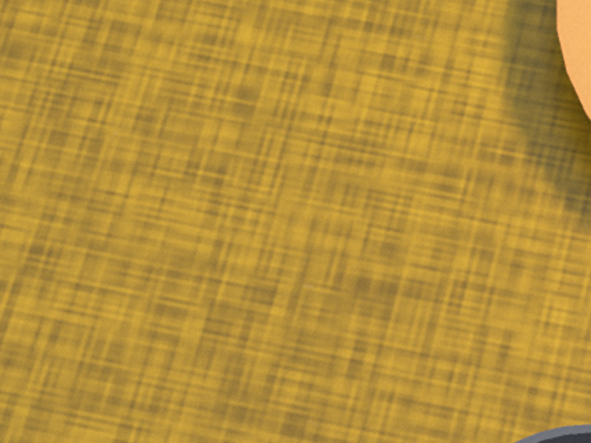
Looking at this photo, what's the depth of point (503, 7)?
1.4m
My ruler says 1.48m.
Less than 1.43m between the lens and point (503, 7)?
Nope
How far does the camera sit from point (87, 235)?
1.42m
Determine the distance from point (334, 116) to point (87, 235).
0.1m
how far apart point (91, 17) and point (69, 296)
0.13m
